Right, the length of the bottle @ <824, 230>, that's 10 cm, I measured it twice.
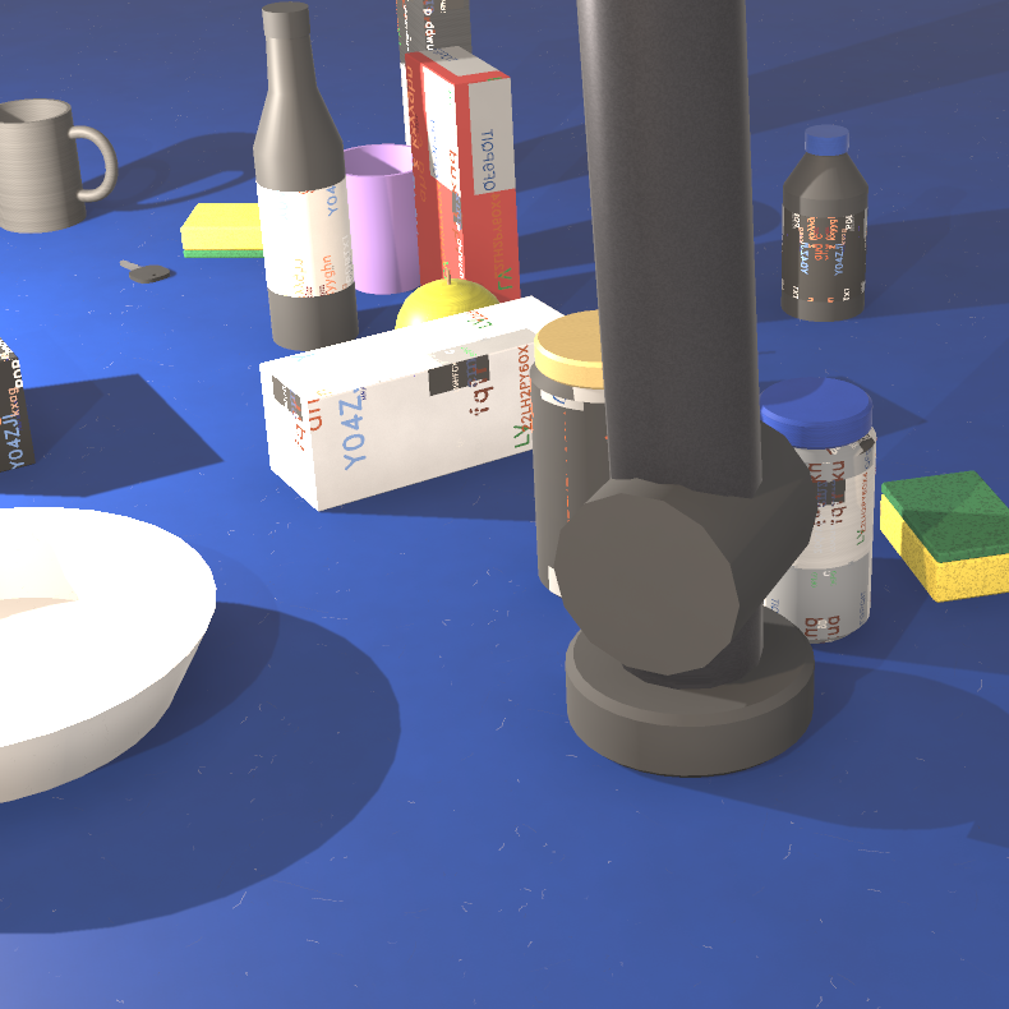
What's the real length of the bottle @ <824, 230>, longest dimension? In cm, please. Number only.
10
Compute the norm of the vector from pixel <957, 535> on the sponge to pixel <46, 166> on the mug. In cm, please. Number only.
63.7
